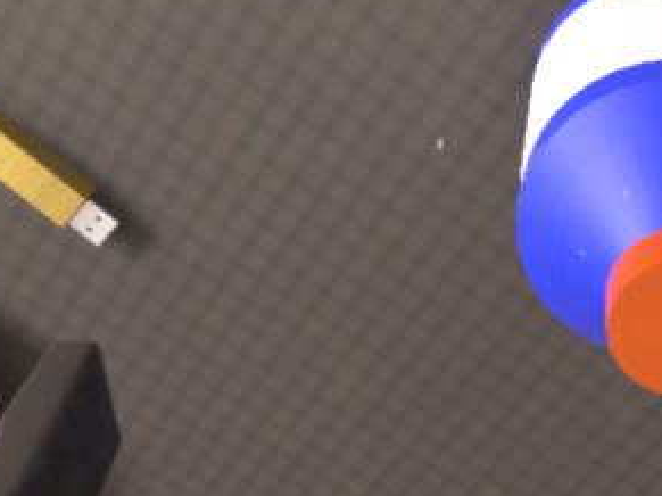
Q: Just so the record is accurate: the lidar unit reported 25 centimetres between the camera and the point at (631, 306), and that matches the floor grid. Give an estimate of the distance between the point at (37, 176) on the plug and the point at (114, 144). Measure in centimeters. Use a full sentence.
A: The straight-line distance between the point at (37, 176) on the plug and the point at (114, 144) is 3.2 centimetres.
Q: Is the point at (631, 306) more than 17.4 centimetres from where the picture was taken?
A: yep
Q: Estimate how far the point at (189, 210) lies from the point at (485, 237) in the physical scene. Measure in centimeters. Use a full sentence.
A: The 3D distance between the point at (485, 237) and the point at (189, 210) comes to 12.3 centimetres.
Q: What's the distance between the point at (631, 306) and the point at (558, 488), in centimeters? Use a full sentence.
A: Measured point to point, the point at (631, 306) and the point at (558, 488) are 26.9 centimetres apart.
